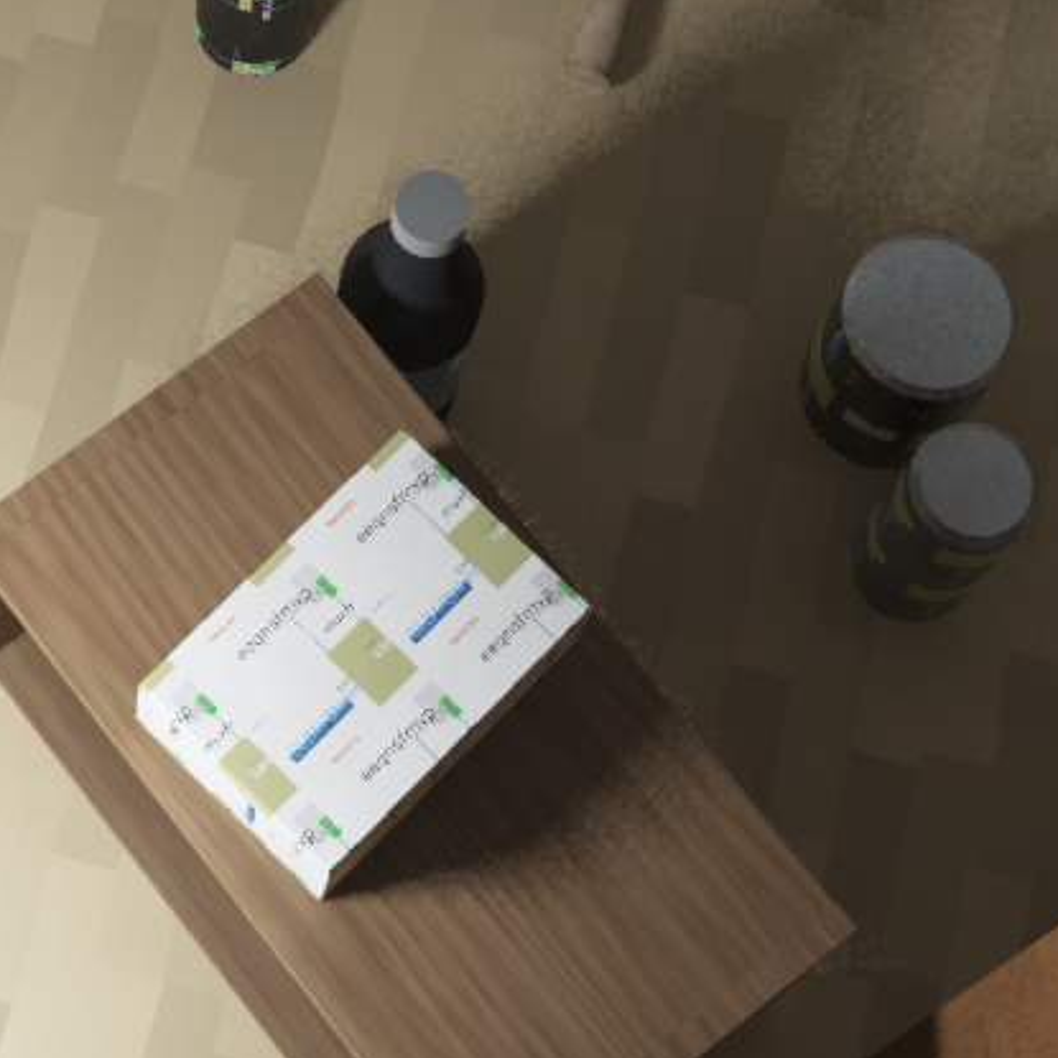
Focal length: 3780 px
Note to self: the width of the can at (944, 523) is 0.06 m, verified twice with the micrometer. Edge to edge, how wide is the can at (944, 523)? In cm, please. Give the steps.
Real size ≈ 6.0 cm (given)
There's nothing to calculate: the width is 6.0 cm.
